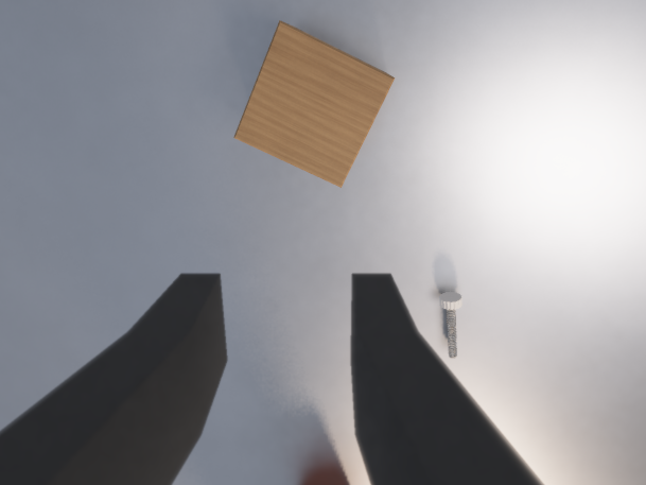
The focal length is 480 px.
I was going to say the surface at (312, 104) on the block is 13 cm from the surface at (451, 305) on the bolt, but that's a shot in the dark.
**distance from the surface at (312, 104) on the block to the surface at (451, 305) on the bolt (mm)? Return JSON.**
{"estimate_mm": 132}

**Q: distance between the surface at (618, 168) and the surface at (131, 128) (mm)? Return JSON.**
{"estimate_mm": 244}

